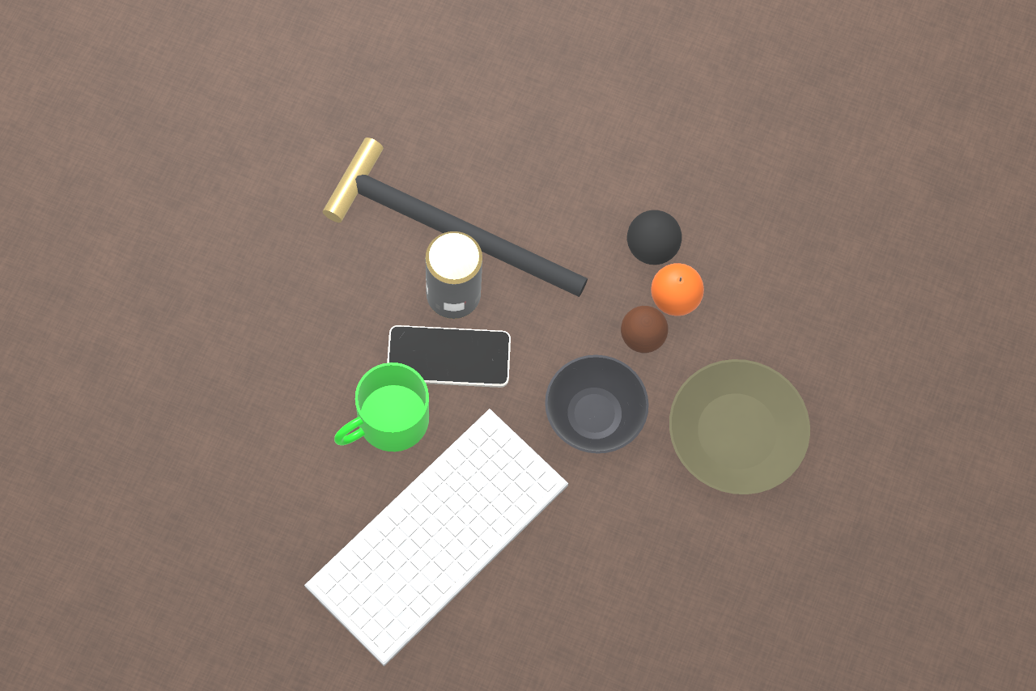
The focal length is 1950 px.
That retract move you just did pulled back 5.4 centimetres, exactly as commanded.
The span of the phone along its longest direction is 15 centimetres.
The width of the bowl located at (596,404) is 12 centimetres.
